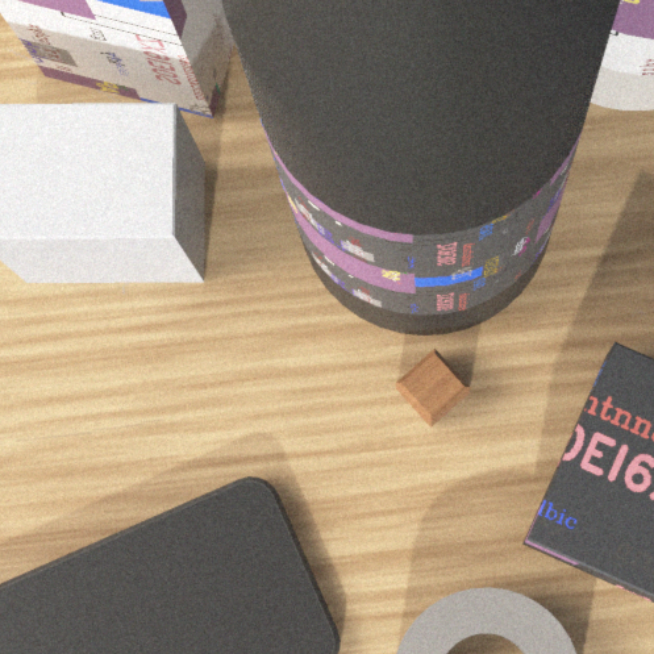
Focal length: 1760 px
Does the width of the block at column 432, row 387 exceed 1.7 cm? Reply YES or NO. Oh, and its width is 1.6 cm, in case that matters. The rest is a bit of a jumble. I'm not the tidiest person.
NO

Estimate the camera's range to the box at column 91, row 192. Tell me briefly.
Along the camera's viewing axis, the box at column 91, row 192 is 46.8 cm out.

